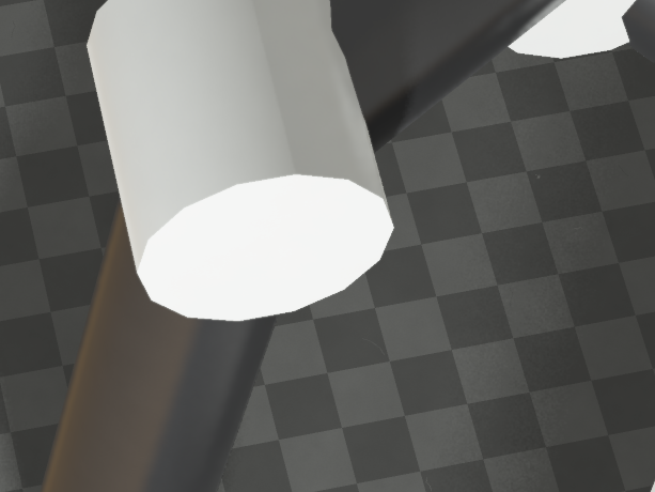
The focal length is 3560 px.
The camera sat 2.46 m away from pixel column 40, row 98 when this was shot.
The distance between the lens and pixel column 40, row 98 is 2.46 m.
